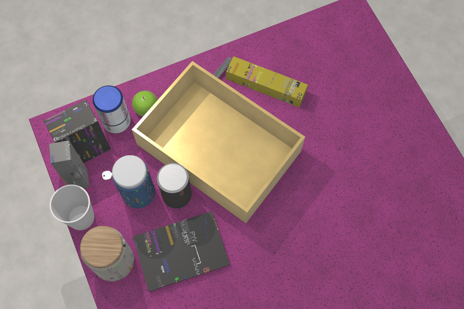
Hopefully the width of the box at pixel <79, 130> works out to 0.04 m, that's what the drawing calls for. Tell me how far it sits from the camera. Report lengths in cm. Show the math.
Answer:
Real size ≈ 7.8 cm
Endpoints: (64, 141), (99, 123)
Size in pixels = √((99 − 64)² + (141 − 123)²) = 39 px
Focal length ≈ 630 px
Distance from the camera = focal length × real size / size in pixels = 630 × 7.8 / 39 = 126.0 cm
